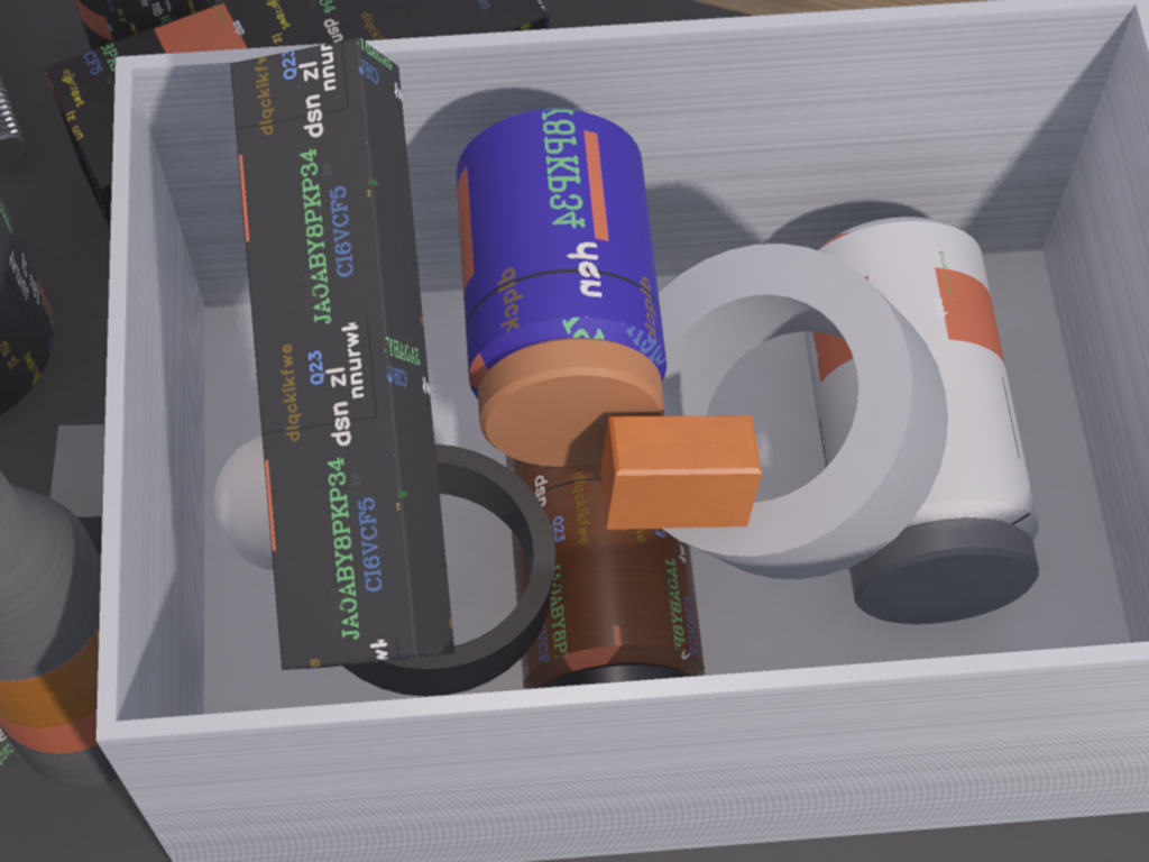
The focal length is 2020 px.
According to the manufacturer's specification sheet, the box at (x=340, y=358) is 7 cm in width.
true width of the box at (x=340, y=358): 7 cm
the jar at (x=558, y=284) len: 16 cm
